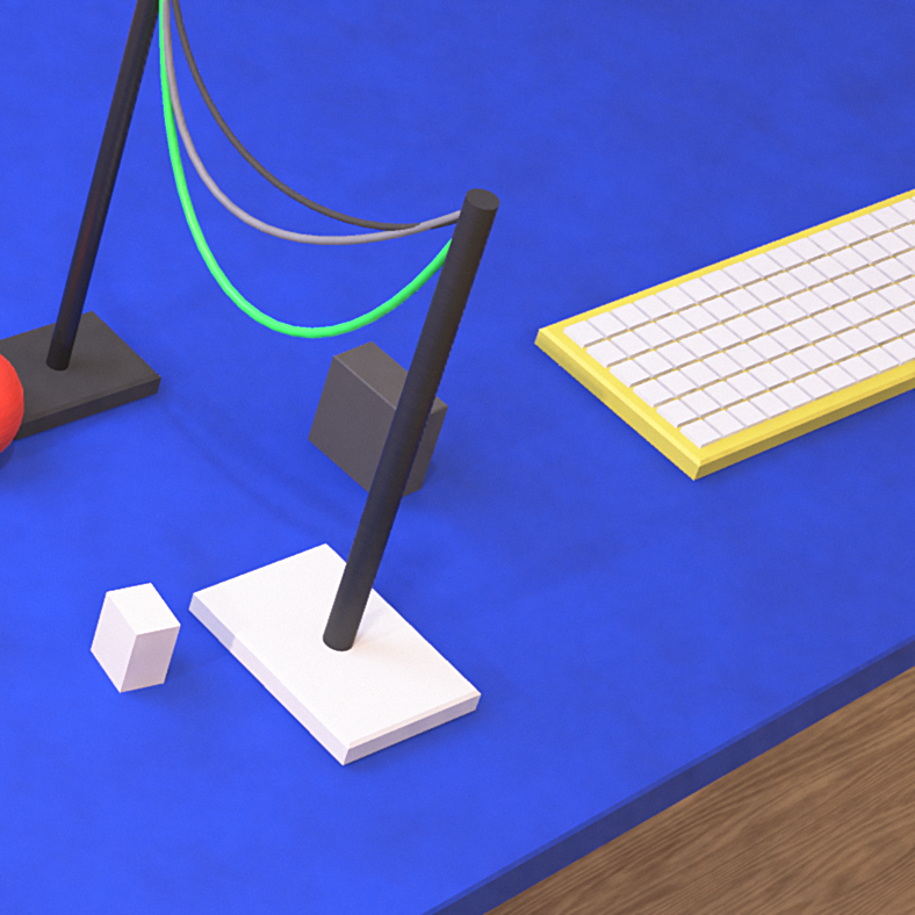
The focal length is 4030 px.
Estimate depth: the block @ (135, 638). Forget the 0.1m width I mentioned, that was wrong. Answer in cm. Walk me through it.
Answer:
True size ≈ 3.9 cm
Edge pixels: (98, 627), (173, 648)
Size in the image = √((173 - 98)² + (648 - 627)²) = 78 px
Depth = focal length · true size / size in the image = 4030 · 3.9 / 78 = 201.5 cm
